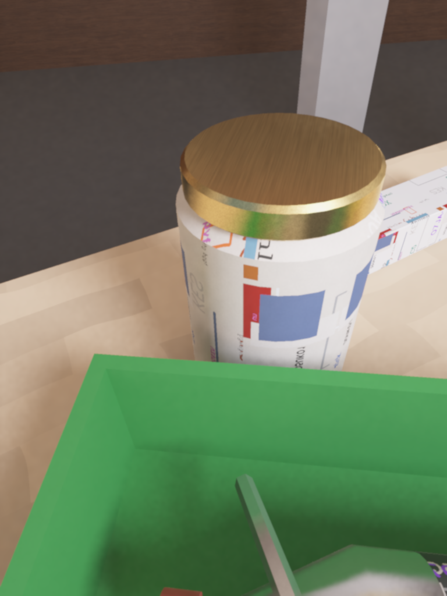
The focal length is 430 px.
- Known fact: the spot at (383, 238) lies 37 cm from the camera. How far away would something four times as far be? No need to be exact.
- 148 cm
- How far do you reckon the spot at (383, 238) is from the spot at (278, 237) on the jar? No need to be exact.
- 22 cm
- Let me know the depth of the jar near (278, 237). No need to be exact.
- 18 cm
